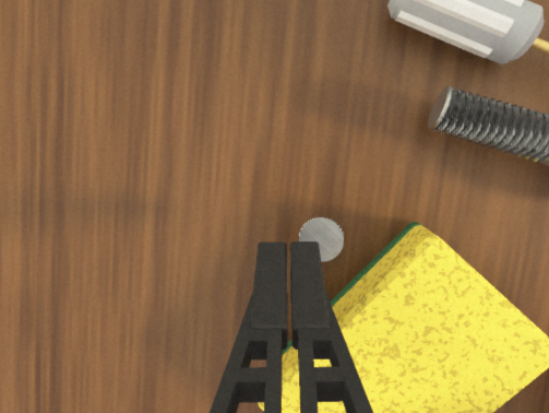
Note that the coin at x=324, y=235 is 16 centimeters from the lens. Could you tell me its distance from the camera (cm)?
16 centimeters
